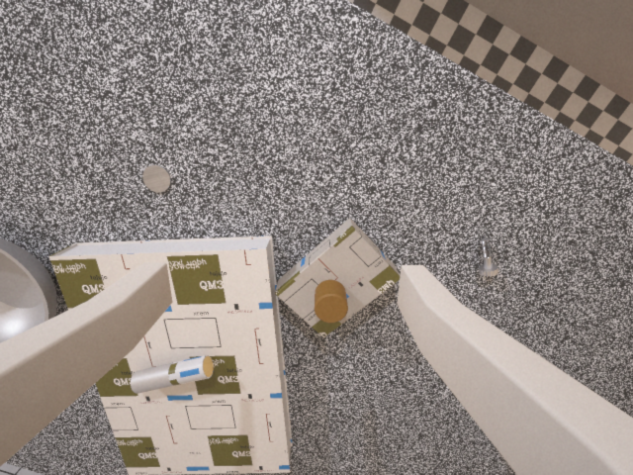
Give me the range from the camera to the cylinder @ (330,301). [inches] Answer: 9 inches
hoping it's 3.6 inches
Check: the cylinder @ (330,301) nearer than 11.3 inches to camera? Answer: yes
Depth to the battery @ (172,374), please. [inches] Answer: 10.2 inches
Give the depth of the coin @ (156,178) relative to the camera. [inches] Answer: 9.7 inches
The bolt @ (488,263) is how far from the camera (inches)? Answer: 10.2 inches
